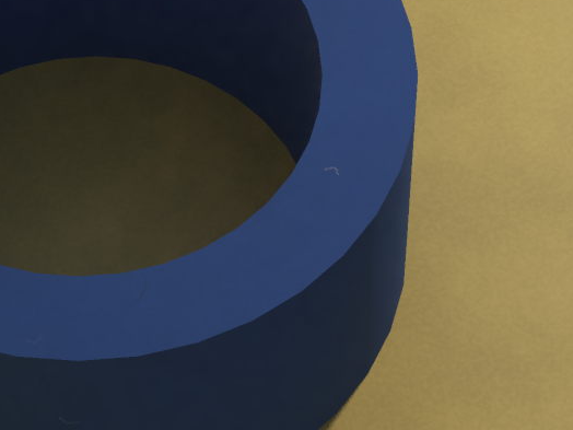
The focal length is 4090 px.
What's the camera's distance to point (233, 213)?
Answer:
about 69.4 centimetres
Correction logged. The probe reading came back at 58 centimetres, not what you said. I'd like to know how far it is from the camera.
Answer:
58 centimetres
